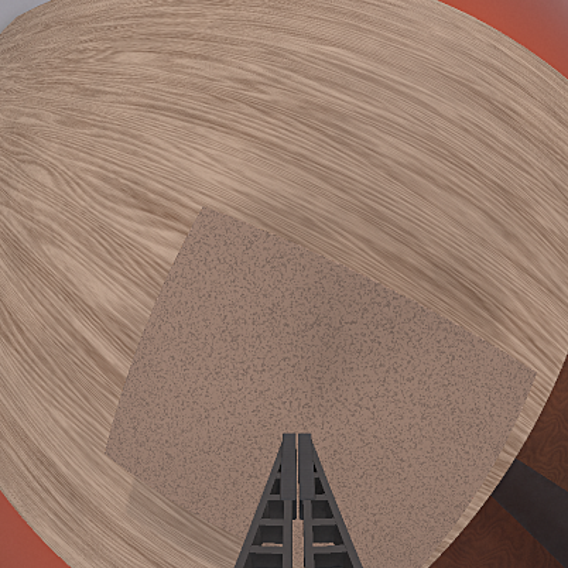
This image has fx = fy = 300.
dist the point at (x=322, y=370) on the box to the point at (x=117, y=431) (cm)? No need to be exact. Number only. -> 13
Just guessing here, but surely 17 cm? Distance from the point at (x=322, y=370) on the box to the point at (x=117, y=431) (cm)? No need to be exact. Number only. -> 13
